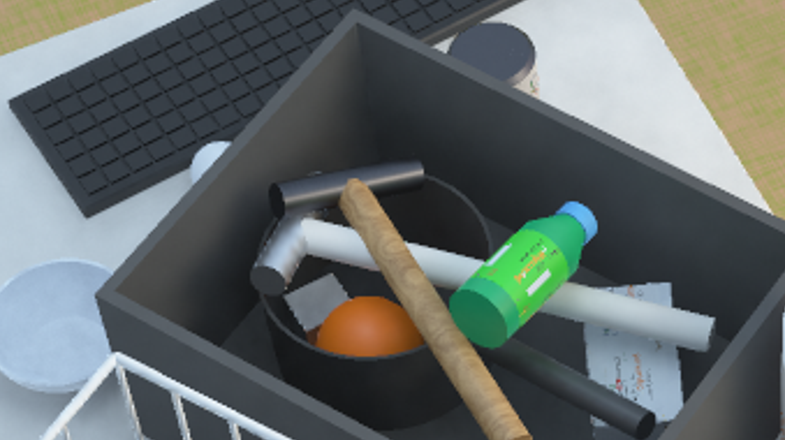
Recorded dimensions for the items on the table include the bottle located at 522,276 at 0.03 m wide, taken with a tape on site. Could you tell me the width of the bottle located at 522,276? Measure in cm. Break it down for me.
Physical size ~ 3.0 cm (your figure)
So the width is 3.0 cm.
